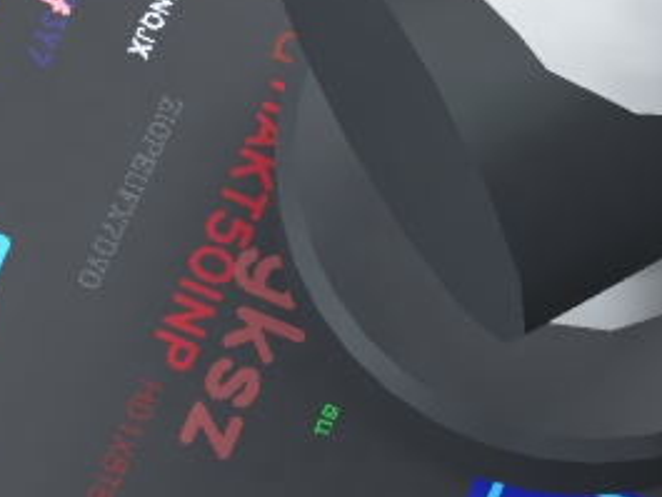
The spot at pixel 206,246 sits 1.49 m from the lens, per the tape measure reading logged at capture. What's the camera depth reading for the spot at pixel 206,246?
1.49 m

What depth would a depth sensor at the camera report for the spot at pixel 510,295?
approx. 1.28 m

